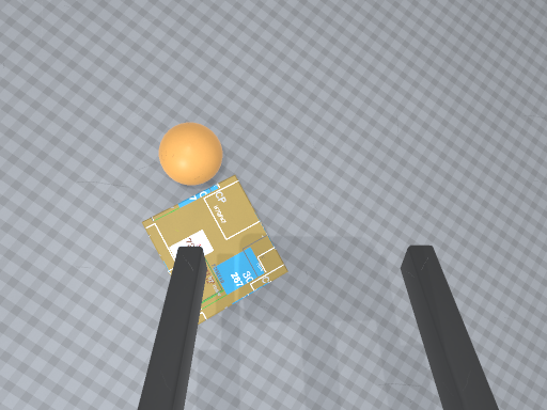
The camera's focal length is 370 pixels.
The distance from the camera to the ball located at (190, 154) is 21.6 centimetres.
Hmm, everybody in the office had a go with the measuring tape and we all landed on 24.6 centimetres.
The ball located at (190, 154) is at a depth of 24.6 centimetres.
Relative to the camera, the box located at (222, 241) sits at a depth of 25.7 centimetres.
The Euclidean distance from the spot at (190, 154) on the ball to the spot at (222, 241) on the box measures 6.4 centimetres.
